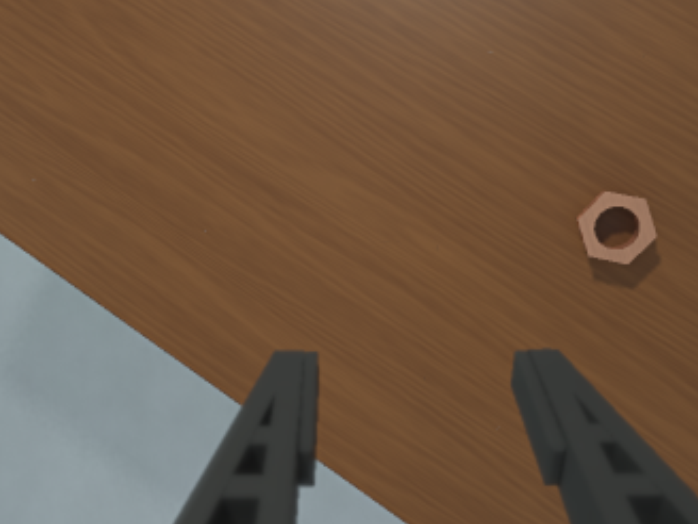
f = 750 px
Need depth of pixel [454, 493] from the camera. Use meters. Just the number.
0.329
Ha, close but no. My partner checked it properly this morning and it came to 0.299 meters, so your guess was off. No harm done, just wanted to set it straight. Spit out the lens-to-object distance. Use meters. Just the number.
0.299
